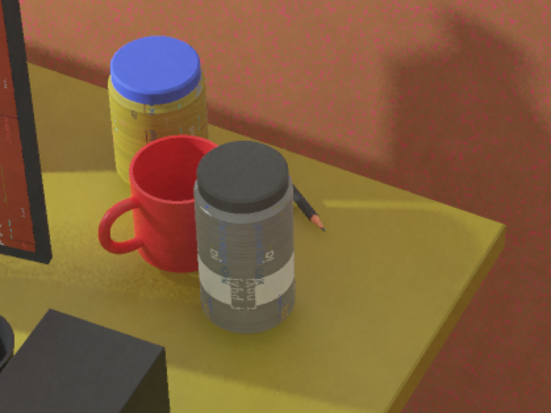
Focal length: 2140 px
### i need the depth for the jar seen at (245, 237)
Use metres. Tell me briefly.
1.61 m from the camera.

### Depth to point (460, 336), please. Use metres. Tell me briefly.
Somewhere near 2.28 m.

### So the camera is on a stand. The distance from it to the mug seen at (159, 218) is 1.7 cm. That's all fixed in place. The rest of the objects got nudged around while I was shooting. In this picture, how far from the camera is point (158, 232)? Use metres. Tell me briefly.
Roughly 1.71 m.

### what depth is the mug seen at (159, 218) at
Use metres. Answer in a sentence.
It looks closer to 1.7 m, so I'd double-check that 1.7 cm.

